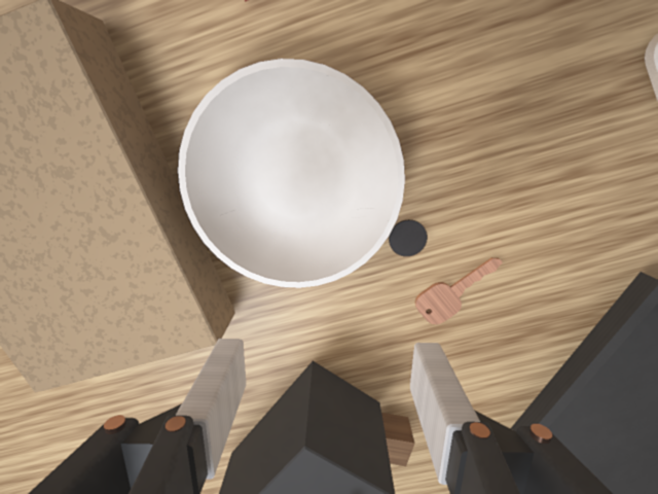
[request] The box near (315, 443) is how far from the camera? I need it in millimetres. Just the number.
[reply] 170
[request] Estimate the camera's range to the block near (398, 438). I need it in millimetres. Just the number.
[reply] 222
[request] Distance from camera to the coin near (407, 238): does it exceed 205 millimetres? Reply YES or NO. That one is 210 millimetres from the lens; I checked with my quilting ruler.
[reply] YES
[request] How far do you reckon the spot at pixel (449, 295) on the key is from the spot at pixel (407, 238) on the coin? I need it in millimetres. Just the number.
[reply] 49
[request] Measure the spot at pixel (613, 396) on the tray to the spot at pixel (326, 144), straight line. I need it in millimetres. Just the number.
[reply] 271
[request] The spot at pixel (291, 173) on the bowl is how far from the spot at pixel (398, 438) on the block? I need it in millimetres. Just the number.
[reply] 194
